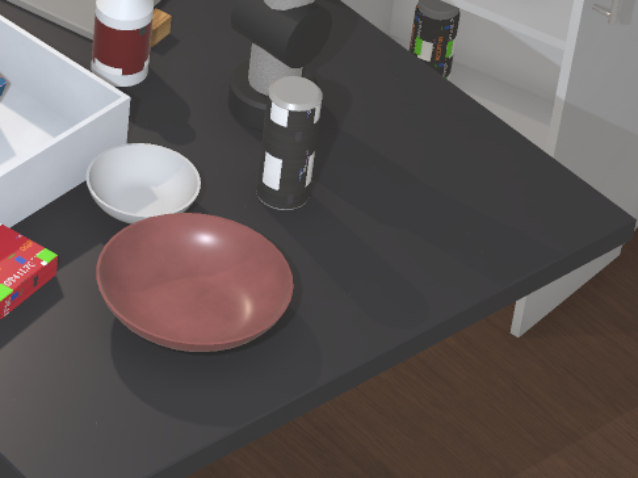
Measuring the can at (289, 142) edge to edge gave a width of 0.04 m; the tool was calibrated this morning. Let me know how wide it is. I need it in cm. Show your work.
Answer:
Real size = 4.0 cm (as stated)
So the width is 4.0 cm.
